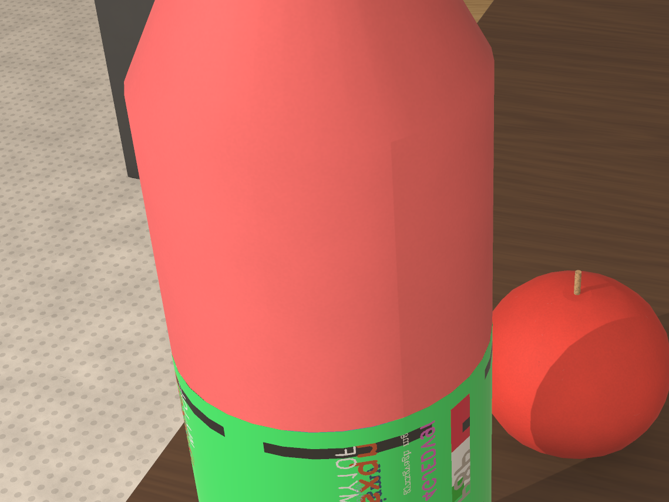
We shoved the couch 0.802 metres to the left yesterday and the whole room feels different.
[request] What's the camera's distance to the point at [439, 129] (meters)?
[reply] ~0.258 metres
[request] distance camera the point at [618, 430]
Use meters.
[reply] ~0.461 metres
